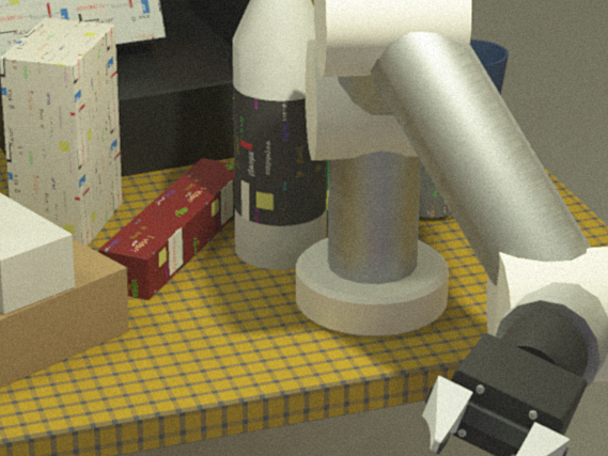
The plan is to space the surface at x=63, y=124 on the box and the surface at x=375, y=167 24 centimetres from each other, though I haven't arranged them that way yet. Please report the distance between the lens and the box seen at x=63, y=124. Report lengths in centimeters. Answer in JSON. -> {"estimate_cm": 153}
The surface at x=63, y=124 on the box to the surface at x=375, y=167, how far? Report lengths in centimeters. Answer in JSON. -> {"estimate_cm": 28}
